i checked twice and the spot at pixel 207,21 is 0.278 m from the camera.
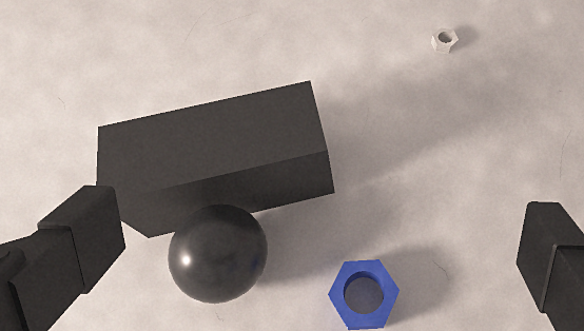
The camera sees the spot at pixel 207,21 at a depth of 0.278 m.
